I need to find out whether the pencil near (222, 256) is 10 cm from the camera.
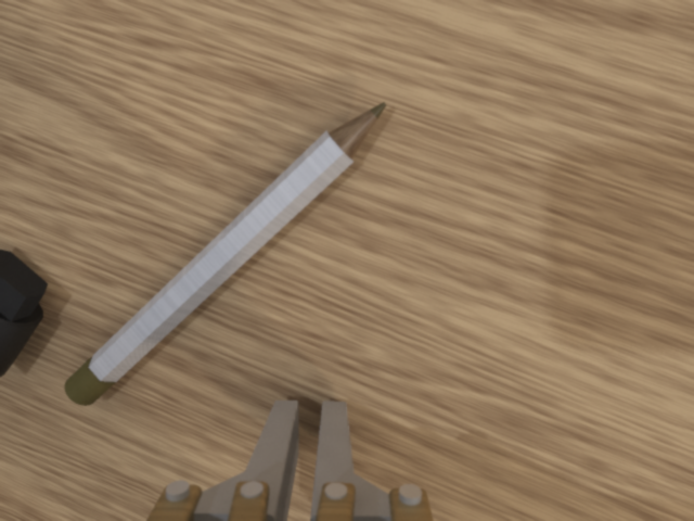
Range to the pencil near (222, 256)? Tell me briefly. Close to 14 cm.
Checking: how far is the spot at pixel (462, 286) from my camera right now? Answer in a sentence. The camera is 14 cm from the spot at pixel (462, 286).
